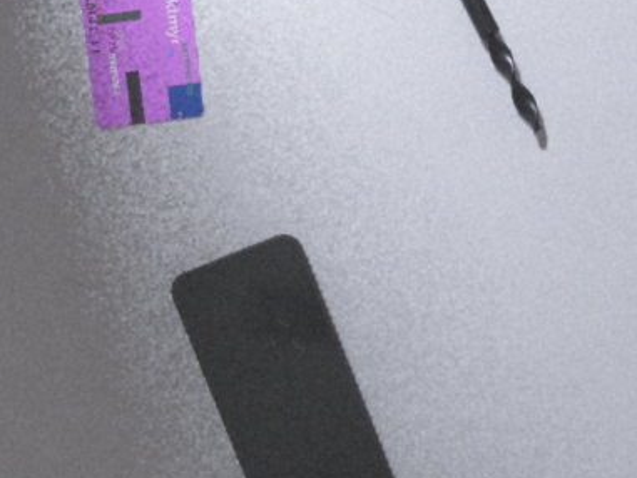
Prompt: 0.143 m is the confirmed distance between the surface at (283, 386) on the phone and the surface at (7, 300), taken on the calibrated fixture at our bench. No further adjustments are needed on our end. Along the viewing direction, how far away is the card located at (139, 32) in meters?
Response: 0.37 meters

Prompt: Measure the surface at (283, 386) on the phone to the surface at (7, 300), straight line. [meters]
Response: 0.143 meters

